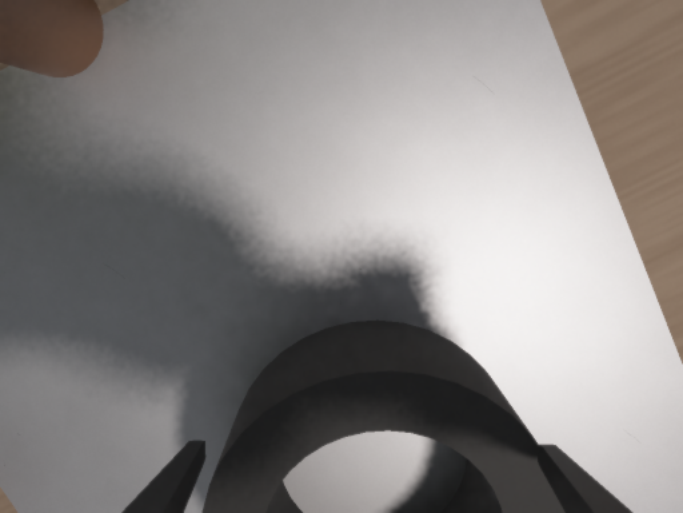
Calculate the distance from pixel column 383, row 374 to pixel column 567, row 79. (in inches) 4.8in
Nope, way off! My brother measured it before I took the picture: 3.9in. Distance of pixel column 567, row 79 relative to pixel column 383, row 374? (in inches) 3.9in
